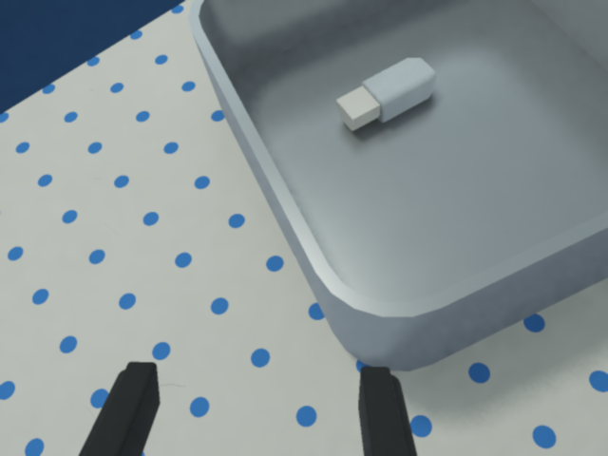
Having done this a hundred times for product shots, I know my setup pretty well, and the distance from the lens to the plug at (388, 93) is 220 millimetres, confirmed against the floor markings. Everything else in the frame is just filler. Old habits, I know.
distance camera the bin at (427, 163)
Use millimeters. 216 millimetres
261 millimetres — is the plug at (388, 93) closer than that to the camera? yes
